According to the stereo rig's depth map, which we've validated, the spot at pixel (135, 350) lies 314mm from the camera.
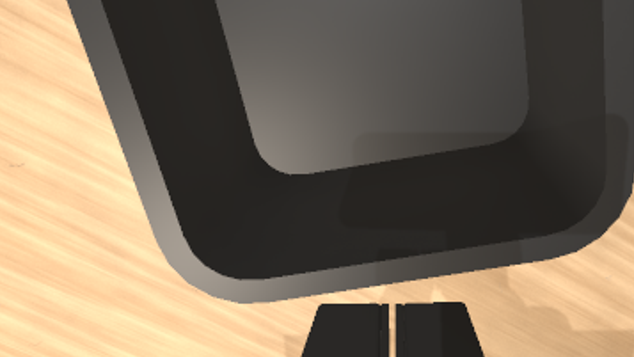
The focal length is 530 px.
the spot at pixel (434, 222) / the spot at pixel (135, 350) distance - 208mm
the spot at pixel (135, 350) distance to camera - 314mm
